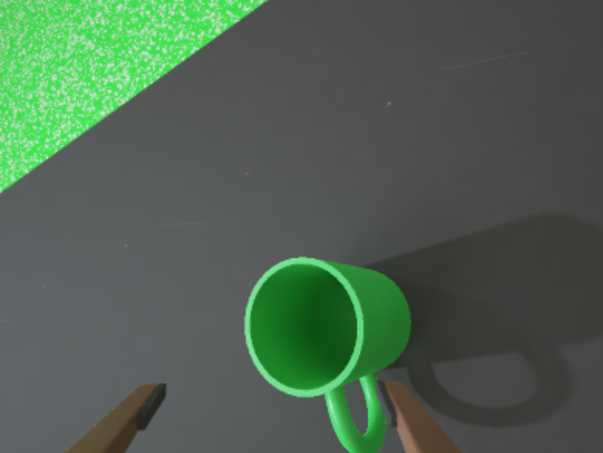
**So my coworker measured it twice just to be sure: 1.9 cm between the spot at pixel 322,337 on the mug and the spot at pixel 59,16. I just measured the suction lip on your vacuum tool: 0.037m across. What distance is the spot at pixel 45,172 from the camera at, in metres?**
0.5m

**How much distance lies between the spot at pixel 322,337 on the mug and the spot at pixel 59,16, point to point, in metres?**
It looks closer to 1.934m, so I'd double-check that 1.9 cm.

